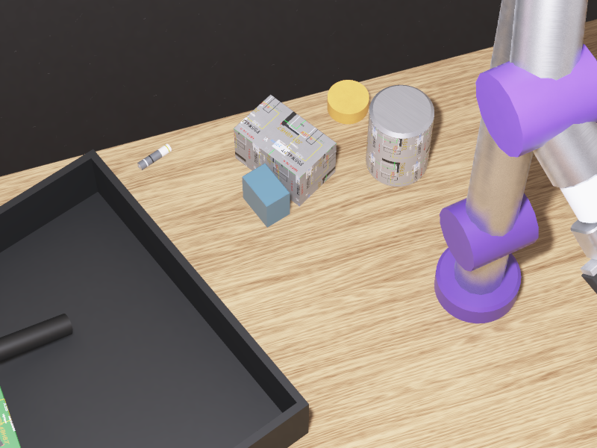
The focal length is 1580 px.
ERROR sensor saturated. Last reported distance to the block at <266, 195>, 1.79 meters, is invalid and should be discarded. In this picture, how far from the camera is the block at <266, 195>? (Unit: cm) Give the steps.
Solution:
True span ≈ 6.6 cm
Opposite edges: (248, 173), (283, 216)
Span in the image = √((283 − 248)² + (216 − 173)²) = 55 px
Distance = focal length × true span / span in the image = 1580 × 6.6 / 55 = 189.6 cm
